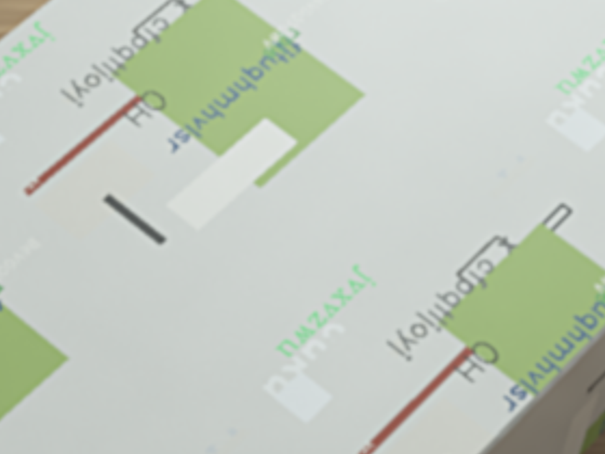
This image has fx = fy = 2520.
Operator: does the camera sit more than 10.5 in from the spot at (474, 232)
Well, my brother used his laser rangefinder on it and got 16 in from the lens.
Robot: Yes
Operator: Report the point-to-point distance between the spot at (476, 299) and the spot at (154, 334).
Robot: 2 in
